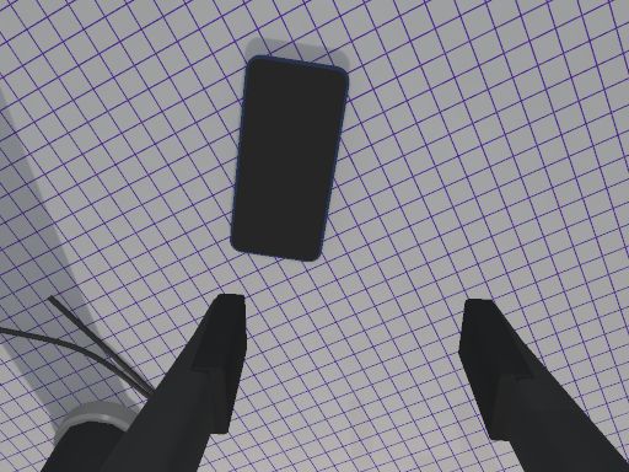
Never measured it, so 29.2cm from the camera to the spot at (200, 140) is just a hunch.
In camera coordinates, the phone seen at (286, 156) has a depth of 41.3cm.
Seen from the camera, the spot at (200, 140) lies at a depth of 41.9cm.
